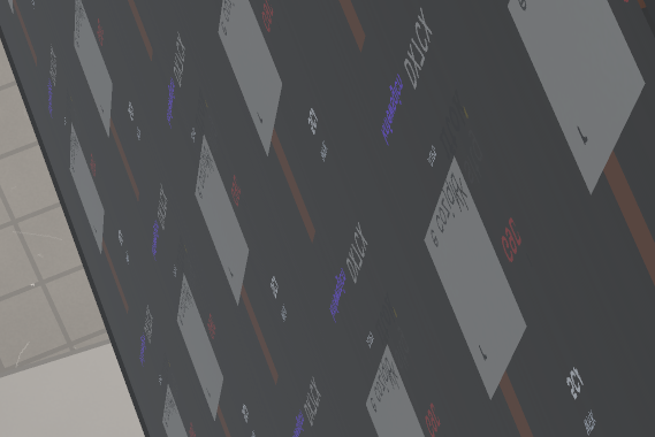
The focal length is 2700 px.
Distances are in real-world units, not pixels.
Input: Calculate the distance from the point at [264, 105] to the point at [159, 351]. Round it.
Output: 17 centimetres.
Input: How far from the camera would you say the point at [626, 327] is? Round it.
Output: 26 centimetres.
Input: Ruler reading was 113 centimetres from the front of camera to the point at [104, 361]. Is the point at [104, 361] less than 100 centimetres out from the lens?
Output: No.
